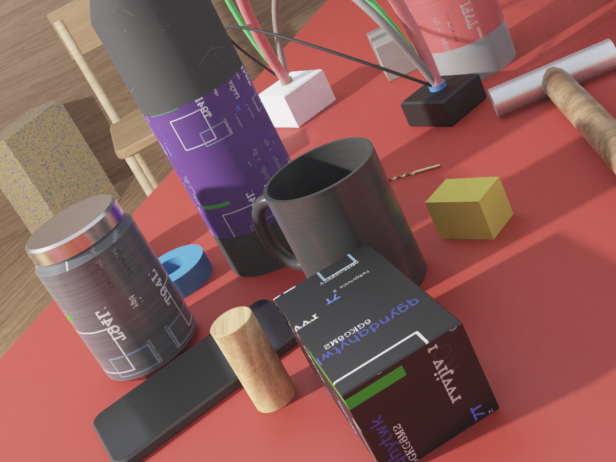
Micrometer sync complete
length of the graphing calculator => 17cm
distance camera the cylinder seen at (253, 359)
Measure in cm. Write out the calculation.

Physical size ~ 6.9 cm
Edges: (225, 312), (282, 407)
Apparent size = sqrt((282 - 225)**2 + (407 - 312)**2) = 111 px
Focal length ~ 810 px
Depth = focal length * physical size / apparent size = 810 * 6.9 / 111 = 50.4 cm
